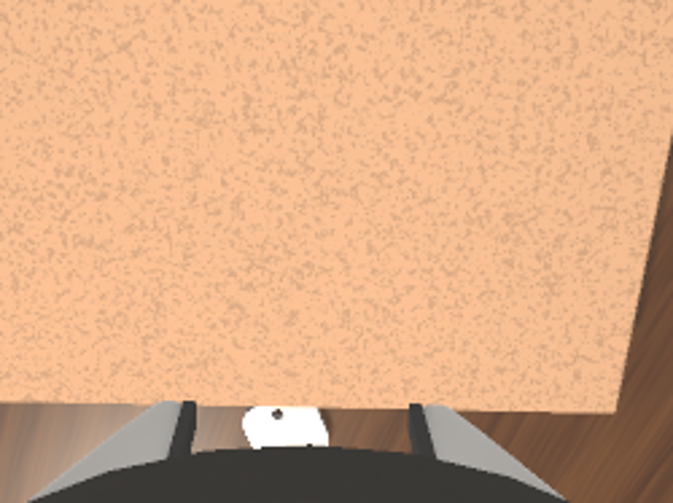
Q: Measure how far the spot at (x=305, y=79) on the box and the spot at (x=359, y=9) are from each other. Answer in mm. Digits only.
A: 20
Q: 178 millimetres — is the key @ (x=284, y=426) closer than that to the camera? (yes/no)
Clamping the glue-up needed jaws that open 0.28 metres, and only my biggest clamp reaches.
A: no
